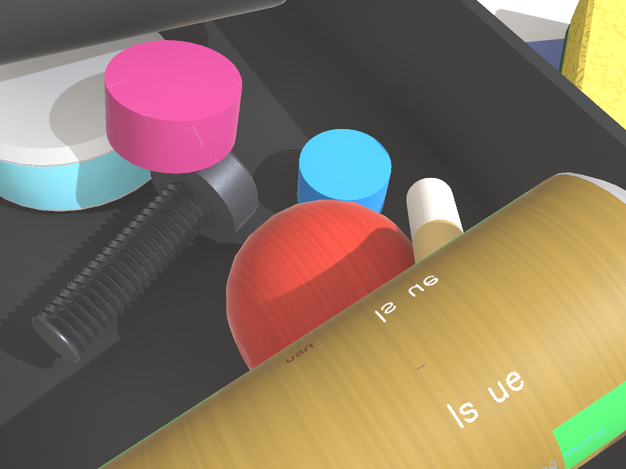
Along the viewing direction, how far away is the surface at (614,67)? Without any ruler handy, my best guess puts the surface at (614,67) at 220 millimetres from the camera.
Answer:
285 millimetres
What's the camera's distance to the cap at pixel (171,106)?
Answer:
229 millimetres
